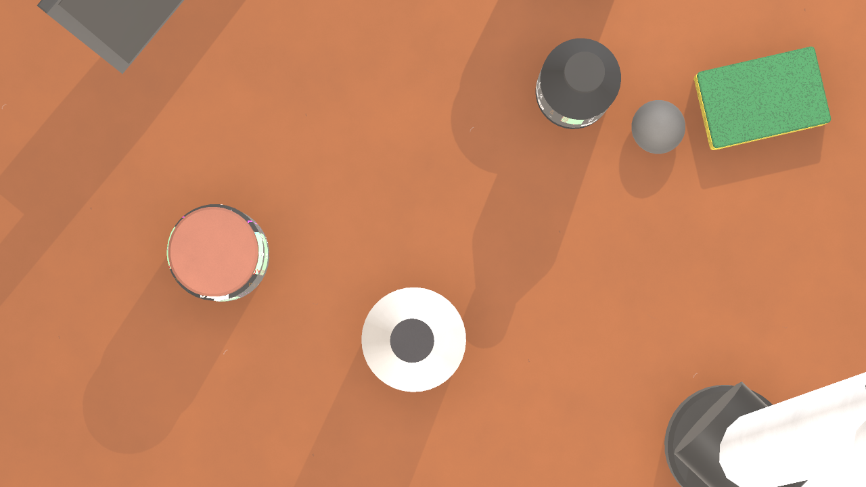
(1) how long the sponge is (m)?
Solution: 0.1 metres
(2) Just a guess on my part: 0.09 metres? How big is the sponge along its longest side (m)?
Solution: 0.1 metres
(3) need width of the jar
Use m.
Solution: 0.08 metres
